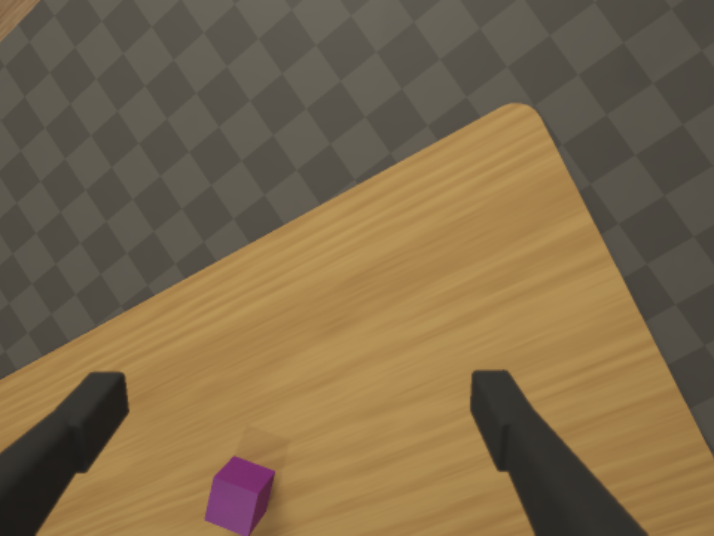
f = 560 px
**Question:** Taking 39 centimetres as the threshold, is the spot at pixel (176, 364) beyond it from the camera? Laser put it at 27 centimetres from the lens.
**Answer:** no

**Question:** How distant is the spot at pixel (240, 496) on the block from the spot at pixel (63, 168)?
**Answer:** 18 centimetres

